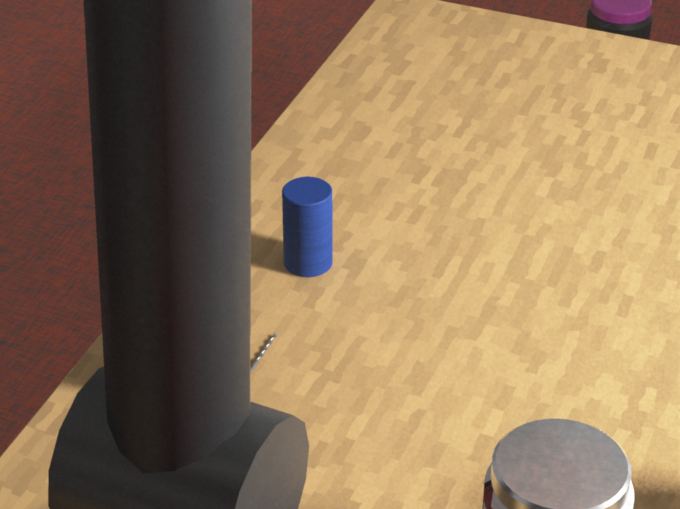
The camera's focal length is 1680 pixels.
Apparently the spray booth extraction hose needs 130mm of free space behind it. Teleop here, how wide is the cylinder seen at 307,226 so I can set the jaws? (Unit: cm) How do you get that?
Depth ≈ 121.9 cm
Endpoints: (282, 226), (332, 226)
Span in the image = 332 - 282 = 50 px
Physical span = depth × span in the image / focal length = 121.9 × 50 / 1680 = 3.6 cm
